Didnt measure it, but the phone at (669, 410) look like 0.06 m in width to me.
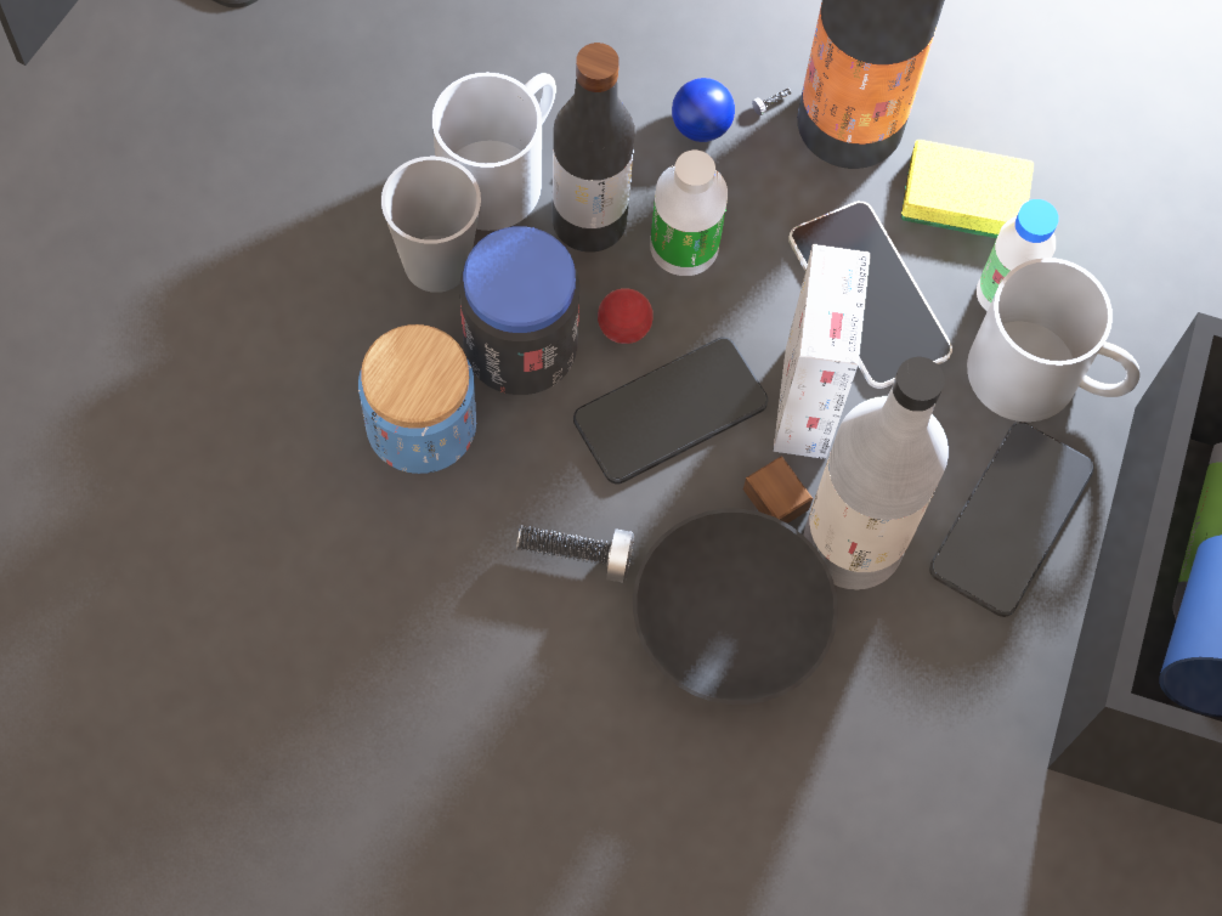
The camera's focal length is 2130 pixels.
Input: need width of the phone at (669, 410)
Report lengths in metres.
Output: 0.07 m
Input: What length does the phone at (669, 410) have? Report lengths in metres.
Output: 0.14 m
